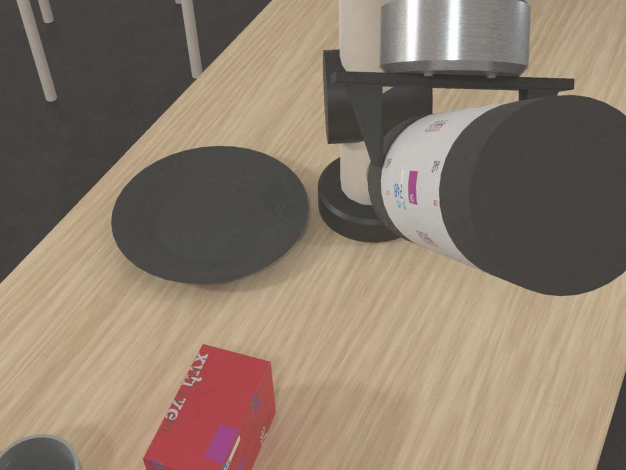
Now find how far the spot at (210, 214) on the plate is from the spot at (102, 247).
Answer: A string stretched from the spot at (210, 214) on the plate to the spot at (102, 247) would measure 0.123m.
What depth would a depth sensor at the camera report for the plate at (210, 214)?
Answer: The depth of the plate at (210, 214) is 0.994m.
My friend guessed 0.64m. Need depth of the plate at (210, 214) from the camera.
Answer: Seen from the camera, the plate at (210, 214) lies at a depth of 0.994m.
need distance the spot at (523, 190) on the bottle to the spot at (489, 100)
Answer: The Euclidean distance from the spot at (523, 190) on the bottle to the spot at (489, 100) measures 0.827m.
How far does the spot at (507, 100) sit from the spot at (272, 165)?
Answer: A string stretched from the spot at (272, 165) to the spot at (507, 100) would measure 0.325m.
